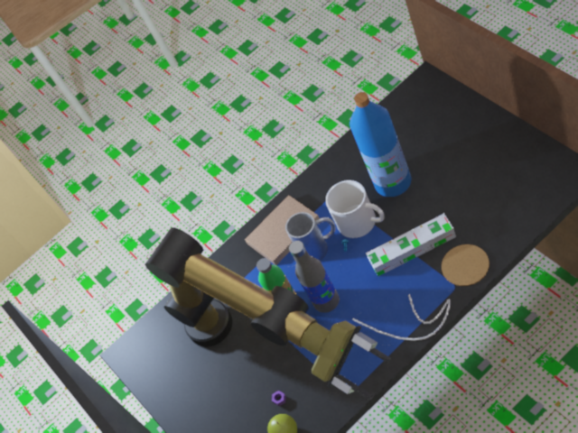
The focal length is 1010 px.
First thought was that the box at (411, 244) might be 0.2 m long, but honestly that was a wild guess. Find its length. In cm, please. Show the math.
Distance ≈ 222.4 cm
Edges: (372, 264), (450, 224)
Apparent span = sqrt((450 - 372)^2 + (264 - 224)^2) = 88 px
Physical span = distance * apparent span / focal length = 222.4 * 88 / 1010 = 19.4 cm
